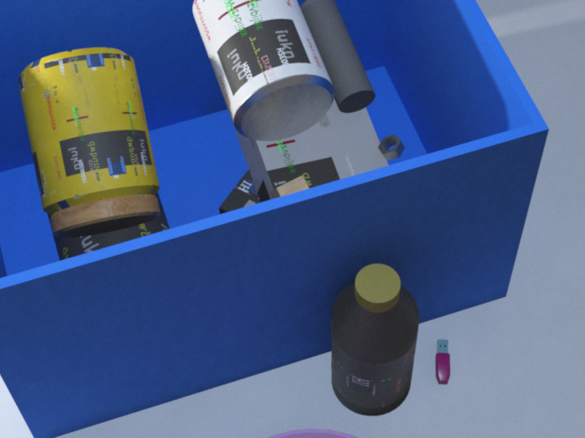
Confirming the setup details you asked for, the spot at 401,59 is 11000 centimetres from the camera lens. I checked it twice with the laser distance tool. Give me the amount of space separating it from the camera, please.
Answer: About 101.6 centimetres, going by the photo. Is 11000 centimetres a typo?
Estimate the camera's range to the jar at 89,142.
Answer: 80.8 centimetres
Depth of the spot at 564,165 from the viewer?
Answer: 101.5 centimetres
